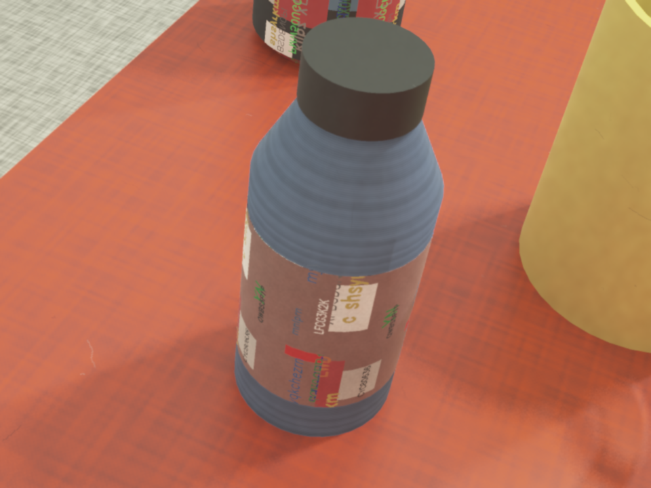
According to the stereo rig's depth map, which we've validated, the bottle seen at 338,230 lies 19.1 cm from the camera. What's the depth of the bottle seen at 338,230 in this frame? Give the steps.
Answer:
Distance from the camera = 19.1 cm, as given
There's nothing to calculate: the depth is 19.1 cm.
